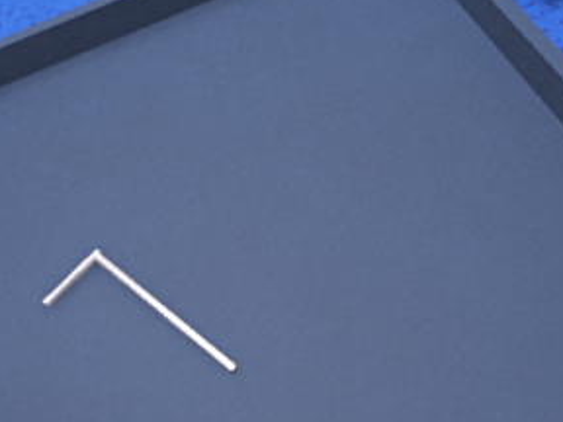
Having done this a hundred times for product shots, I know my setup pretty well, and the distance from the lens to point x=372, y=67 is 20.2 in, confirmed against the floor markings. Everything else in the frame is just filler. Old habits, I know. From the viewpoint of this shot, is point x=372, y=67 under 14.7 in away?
nope
